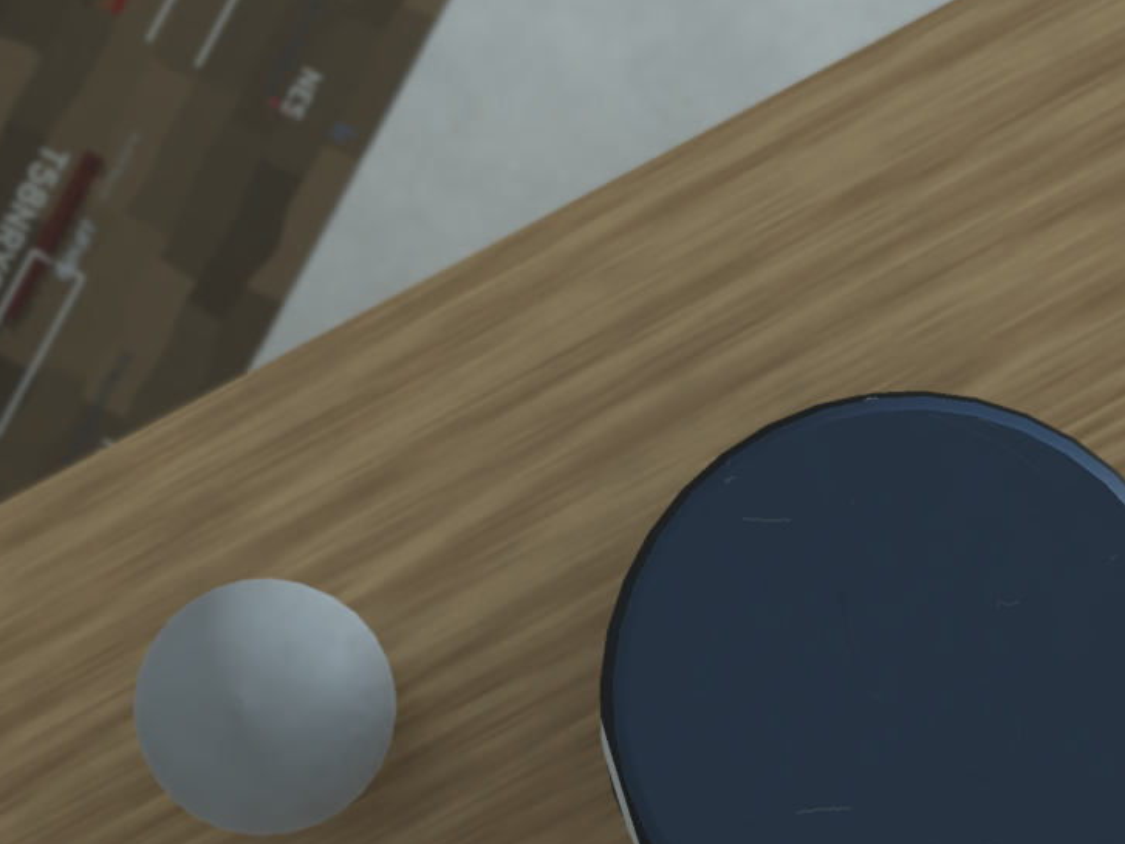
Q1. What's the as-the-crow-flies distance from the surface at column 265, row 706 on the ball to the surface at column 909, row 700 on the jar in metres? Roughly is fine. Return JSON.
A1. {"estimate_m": 0.12}

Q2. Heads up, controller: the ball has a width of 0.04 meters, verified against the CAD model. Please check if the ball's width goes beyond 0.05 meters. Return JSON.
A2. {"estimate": false}

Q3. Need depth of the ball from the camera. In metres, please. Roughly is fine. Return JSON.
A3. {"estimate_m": 0.4}

